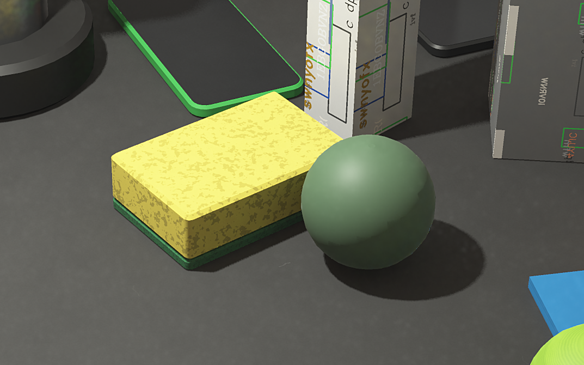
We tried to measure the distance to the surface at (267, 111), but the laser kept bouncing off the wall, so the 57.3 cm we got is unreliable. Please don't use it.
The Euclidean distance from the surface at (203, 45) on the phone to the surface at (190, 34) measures 1.6 cm.
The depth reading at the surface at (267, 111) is 90.2 cm.
